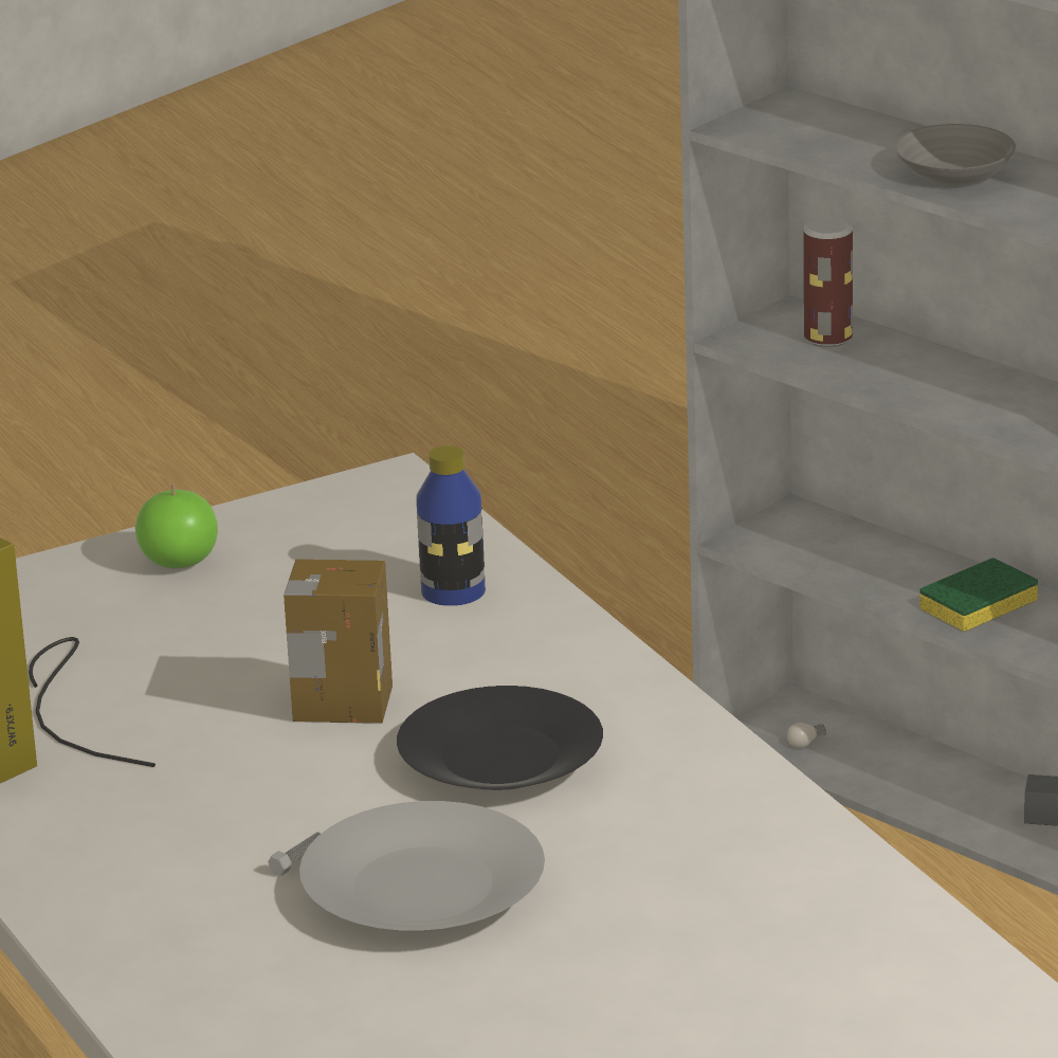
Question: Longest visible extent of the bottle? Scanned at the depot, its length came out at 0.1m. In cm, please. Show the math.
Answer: Physical span = 10.0 cm (given)
No estimate is needed, so the answer is 10.0 cm.
